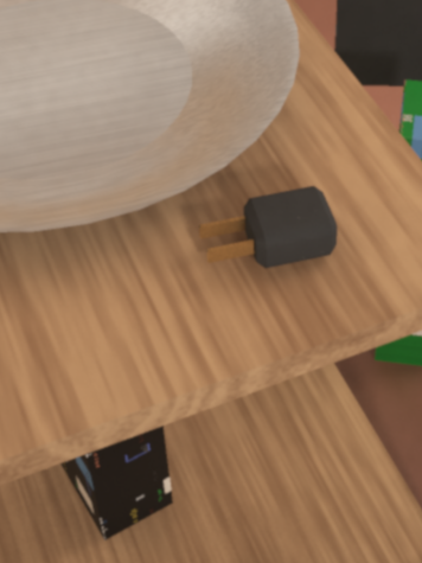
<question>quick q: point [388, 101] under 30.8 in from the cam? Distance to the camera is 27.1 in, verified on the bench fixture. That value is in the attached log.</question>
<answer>Yes</answer>
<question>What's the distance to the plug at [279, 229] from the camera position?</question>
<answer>About 13.3 in</answer>
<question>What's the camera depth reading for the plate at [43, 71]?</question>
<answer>About 16.2 in</answer>
